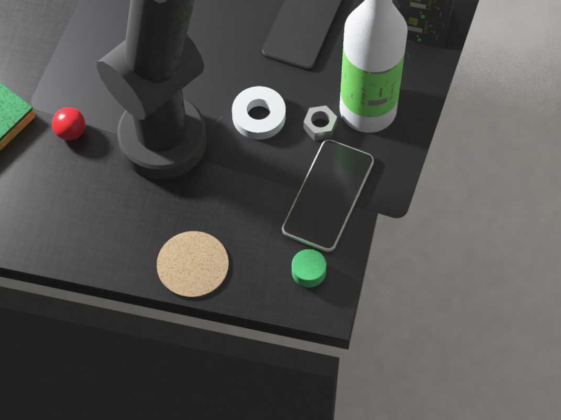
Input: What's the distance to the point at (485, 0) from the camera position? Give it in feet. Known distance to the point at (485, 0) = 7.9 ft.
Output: The depth at the point at (485, 0) is 7.9 ft.
